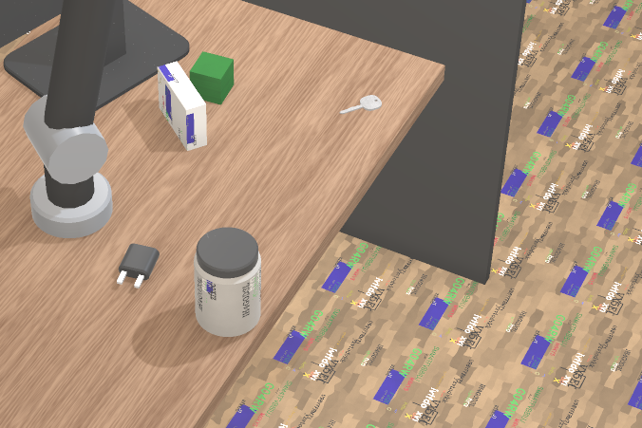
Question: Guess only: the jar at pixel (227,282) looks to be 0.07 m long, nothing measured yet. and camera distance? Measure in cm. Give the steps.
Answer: True size ~ 12.9 cm
Opposite edges: (227, 227), (227, 336)
Size in pixels = 336 - 227 = 109 px
Focal length ~ 1780 px
Distance = focal length * true size / size in pixels = 1780 * 12.9 / 109 = 210.7 cm
